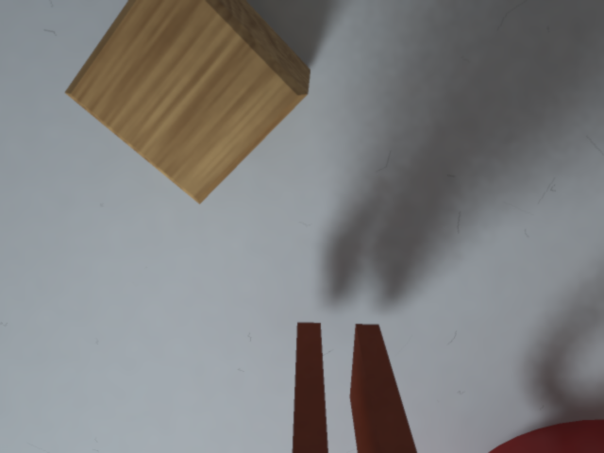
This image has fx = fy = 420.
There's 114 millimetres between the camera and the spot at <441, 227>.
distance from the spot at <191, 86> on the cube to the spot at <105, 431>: 149 millimetres.
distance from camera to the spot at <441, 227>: 114 millimetres.
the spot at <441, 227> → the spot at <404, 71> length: 43 millimetres.
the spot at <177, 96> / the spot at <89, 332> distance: 100 millimetres.
